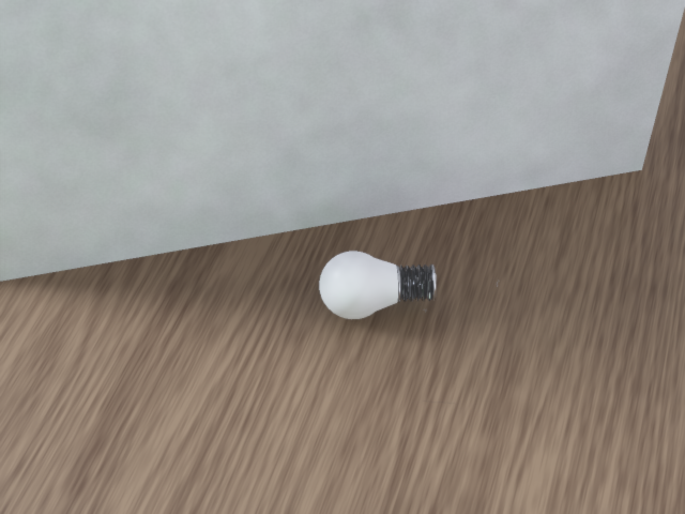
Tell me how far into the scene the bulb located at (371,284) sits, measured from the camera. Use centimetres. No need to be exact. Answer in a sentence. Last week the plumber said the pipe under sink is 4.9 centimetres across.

The bulb located at (371,284) sits about 39 centimetres away.

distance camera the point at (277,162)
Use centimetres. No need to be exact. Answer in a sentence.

It's 41 centimetres away.

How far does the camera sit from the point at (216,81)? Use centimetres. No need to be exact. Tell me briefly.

38 centimetres, roughly.

